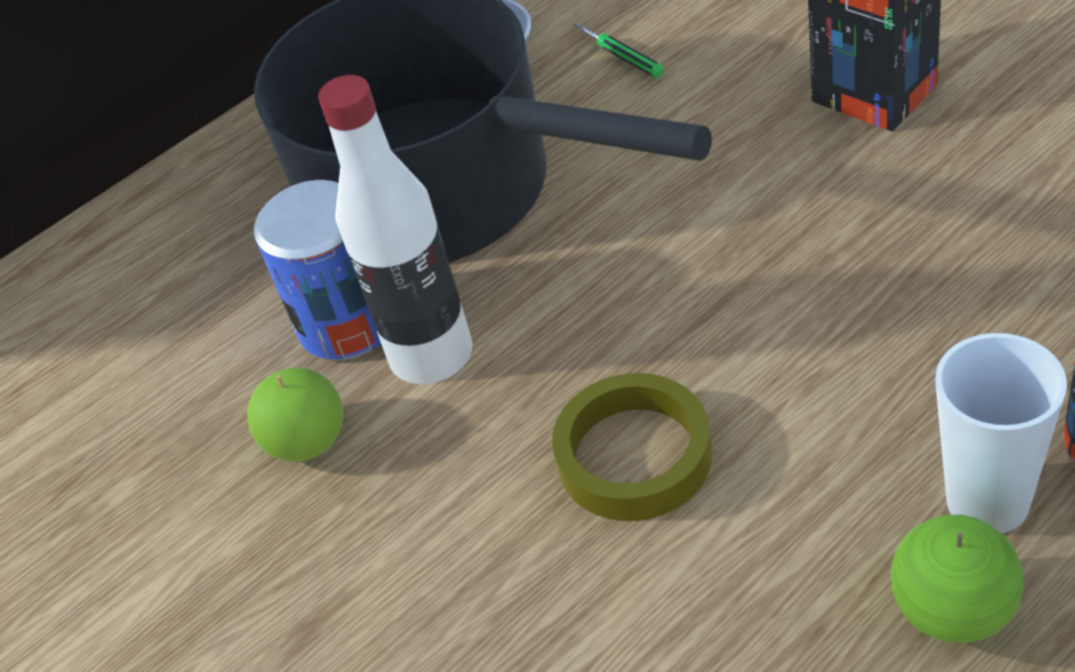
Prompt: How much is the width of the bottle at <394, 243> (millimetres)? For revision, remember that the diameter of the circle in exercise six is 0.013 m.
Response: About 58 mm.

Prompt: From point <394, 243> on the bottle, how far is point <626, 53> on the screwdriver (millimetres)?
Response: About 370 mm.

